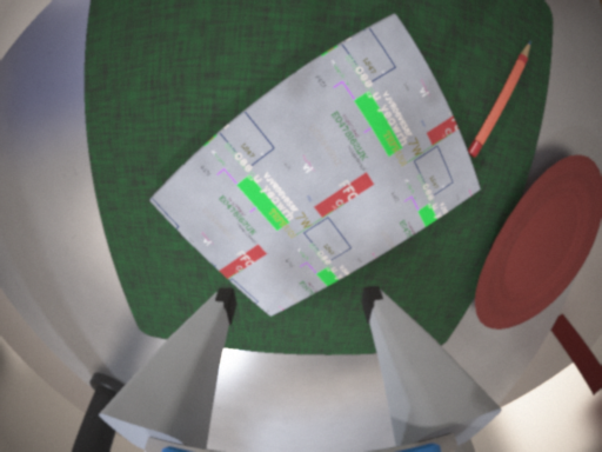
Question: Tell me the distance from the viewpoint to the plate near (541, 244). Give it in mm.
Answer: 198 mm.

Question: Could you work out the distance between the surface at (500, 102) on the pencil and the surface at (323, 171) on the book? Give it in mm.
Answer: Around 138 mm, point to point.

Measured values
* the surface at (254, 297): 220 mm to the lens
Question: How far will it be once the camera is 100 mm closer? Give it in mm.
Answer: Going by the figure you gave, it's 120 mm.

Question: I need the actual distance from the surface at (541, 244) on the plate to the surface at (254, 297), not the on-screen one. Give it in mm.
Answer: Straight line: 319 mm.

